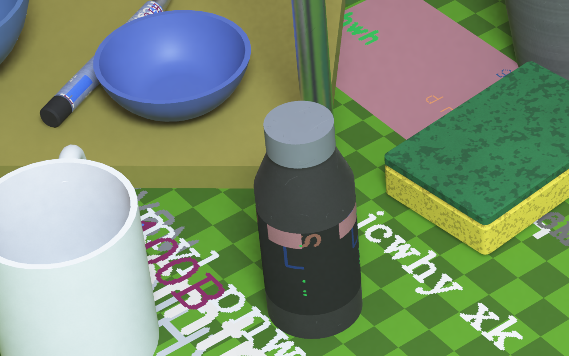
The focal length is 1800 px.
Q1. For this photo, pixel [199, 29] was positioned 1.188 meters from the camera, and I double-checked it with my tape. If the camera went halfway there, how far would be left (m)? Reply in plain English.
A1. That comes to 0.594 meters.

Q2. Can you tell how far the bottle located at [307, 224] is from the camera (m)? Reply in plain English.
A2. The scene depth at the bottle located at [307, 224] is 0.964 meters.

